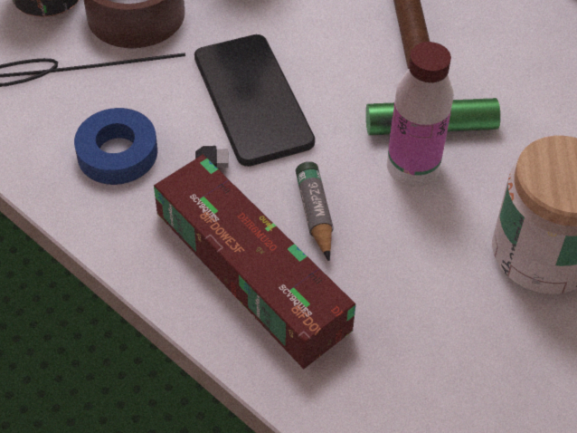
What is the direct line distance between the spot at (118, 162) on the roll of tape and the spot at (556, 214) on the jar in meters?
0.344 m

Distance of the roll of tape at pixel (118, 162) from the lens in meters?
0.859 m

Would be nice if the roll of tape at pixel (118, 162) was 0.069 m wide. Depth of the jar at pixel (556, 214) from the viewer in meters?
0.734 m

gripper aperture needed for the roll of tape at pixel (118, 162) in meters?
0.067 m

